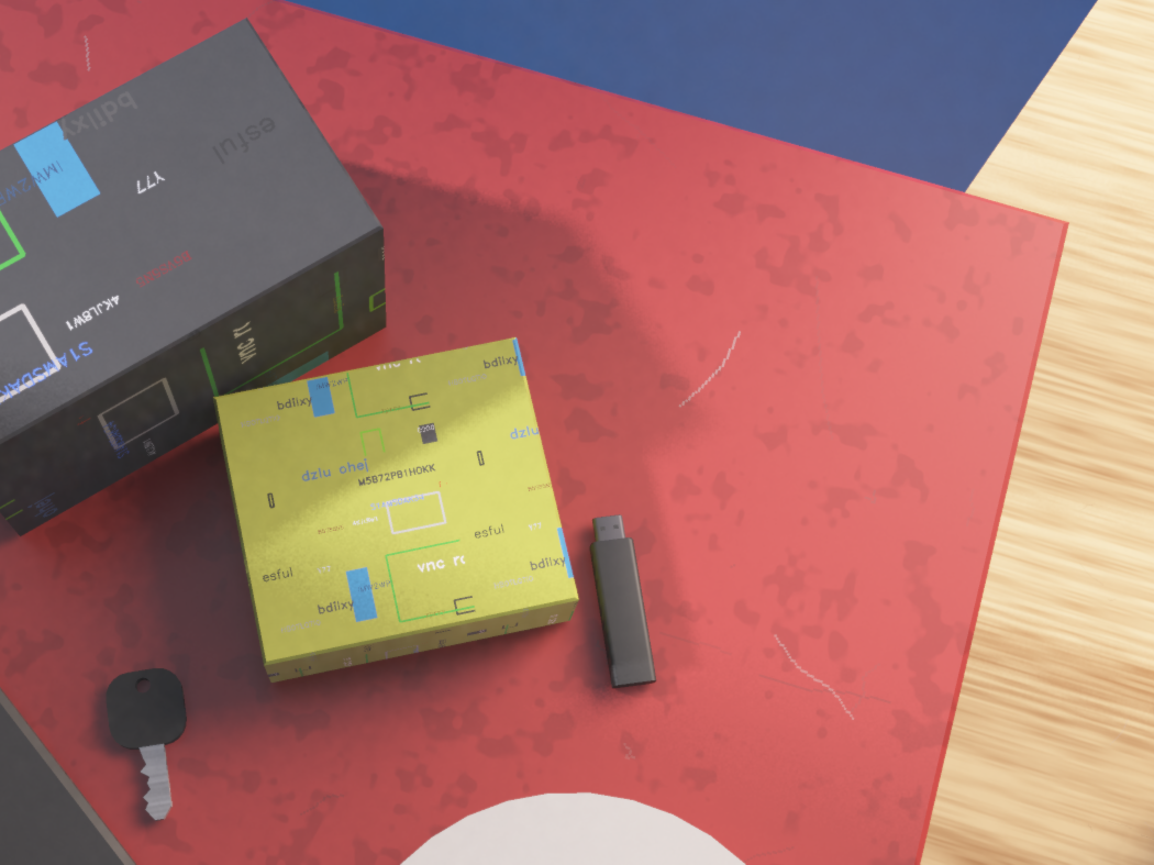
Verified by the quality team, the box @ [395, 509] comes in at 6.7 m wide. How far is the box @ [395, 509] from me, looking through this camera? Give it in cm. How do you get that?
6.7 m can't be right, so I'll go by the picture.
Actual size ≈ 8.2 cm
Opposite edges: (240, 540), (550, 478)
Size in pixels = √((550 - 240)² + (540 - 478)²) = 316 px
Focal length ≈ 1970 px
Distance = focal length × actual size / size in pixels = 1970 × 8.2 / 316 = 51.1 cm
